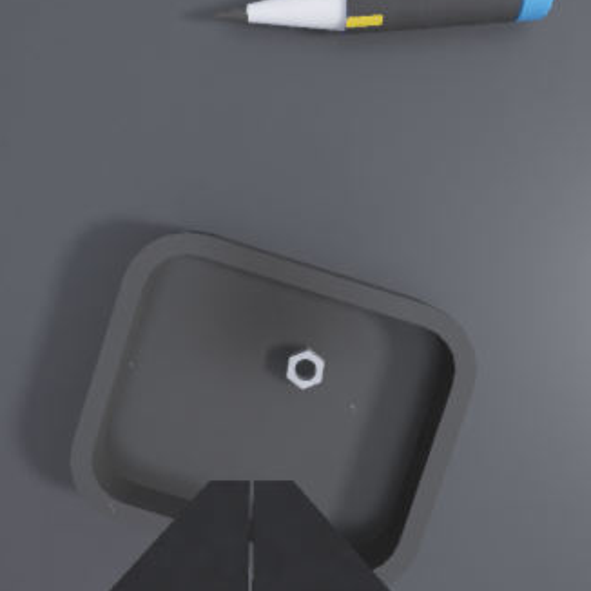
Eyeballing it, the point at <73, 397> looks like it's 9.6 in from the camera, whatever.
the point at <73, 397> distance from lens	7.6 in
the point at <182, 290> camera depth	7.3 in
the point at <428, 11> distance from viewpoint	6.6 in
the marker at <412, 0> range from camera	6.6 in
